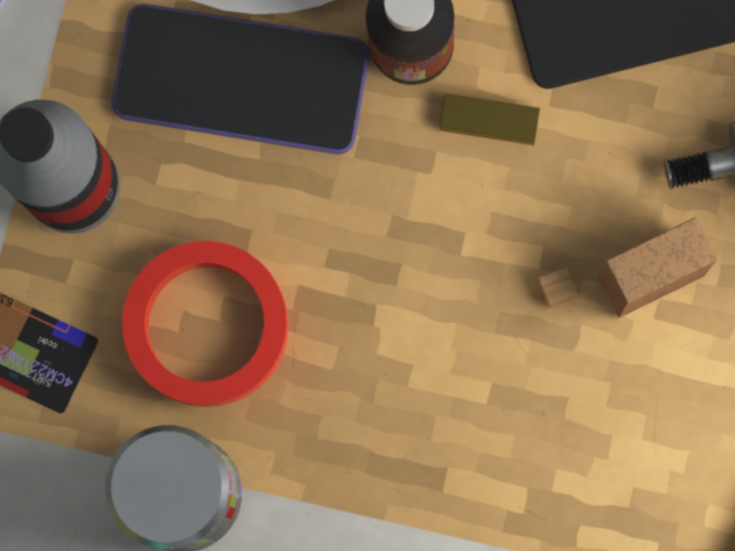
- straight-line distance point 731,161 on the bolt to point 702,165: 0.02m
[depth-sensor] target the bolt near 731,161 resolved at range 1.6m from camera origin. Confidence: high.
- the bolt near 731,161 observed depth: 1.6m
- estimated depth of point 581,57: 1.64m
